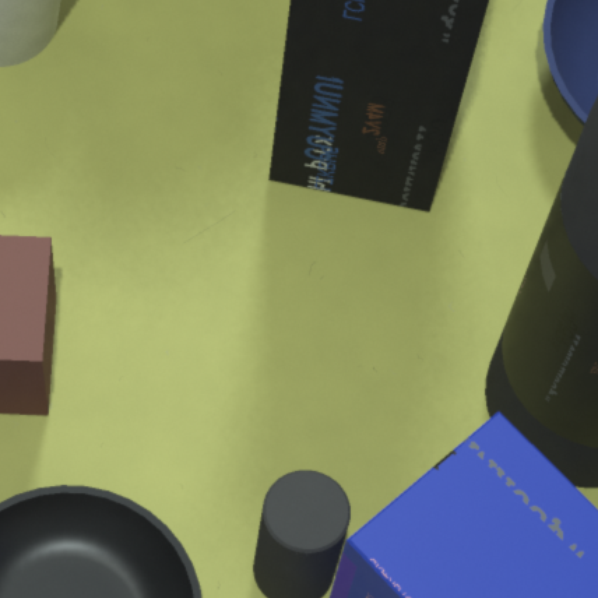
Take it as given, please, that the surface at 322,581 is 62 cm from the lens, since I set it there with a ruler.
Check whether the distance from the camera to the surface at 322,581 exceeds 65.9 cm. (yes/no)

no

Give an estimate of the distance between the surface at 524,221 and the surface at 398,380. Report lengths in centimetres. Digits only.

8

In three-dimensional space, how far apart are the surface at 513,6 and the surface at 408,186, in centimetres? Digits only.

10.1

